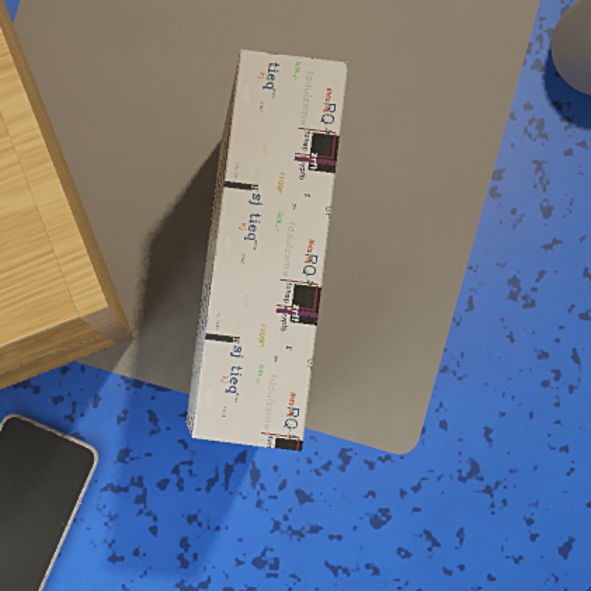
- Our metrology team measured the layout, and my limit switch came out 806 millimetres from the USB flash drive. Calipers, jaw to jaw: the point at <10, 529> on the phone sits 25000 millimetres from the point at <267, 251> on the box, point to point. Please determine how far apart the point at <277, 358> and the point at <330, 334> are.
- about 288 millimetres
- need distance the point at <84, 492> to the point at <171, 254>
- about 170 millimetres
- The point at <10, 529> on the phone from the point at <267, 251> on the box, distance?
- About 353 millimetres, going by the photo. Is 25000 millimetres a typo?
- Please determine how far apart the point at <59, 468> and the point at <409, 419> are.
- about 237 millimetres
